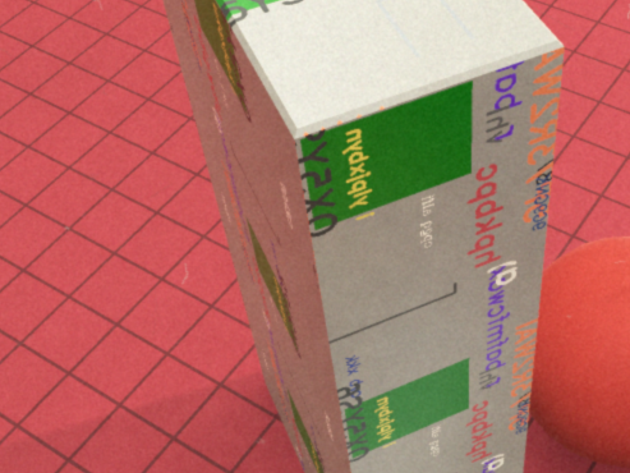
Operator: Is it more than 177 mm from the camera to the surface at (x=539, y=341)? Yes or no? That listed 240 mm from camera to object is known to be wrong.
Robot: Yes.
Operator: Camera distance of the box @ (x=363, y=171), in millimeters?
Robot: 135
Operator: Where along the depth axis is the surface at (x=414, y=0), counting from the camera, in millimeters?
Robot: 141
